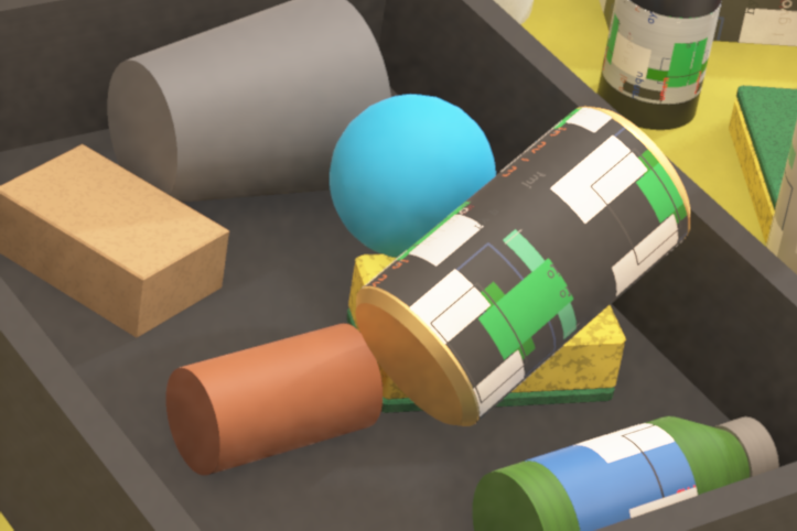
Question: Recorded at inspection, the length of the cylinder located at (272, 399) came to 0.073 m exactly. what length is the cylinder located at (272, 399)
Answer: The longest visible dimension of the cylinder located at (272, 399) is 0.073 m.

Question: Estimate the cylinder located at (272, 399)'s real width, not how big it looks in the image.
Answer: For the cylinder located at (272, 399), the width is 0.037 m.

